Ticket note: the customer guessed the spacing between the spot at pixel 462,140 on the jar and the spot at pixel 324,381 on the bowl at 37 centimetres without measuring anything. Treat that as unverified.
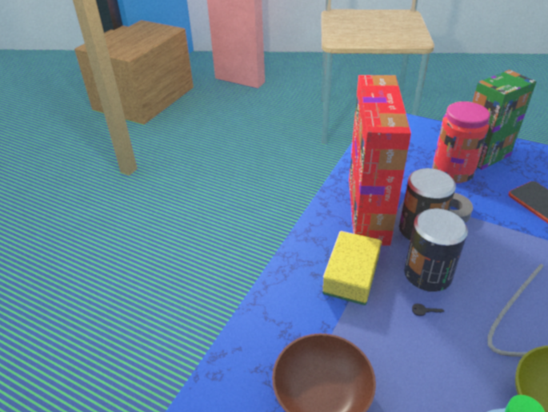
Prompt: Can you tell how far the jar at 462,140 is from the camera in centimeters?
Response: Somewhere near 87.9 centimetres.

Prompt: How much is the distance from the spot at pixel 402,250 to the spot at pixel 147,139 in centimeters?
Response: It's about 170.8 centimetres.

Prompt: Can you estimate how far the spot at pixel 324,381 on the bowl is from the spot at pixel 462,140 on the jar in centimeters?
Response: My estimate is 49.9 centimetres.

